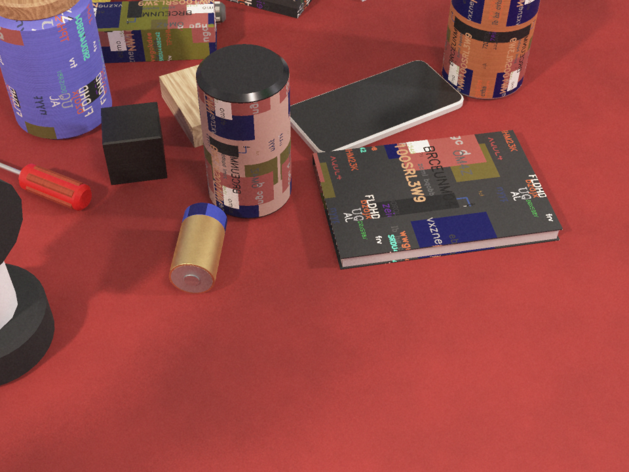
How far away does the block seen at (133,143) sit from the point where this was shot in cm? 70.2
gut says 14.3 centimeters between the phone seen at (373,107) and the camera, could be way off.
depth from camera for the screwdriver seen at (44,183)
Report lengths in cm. 70.2
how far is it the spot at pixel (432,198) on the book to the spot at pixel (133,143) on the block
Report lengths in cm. 23.6
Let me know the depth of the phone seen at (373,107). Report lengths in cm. 78.6
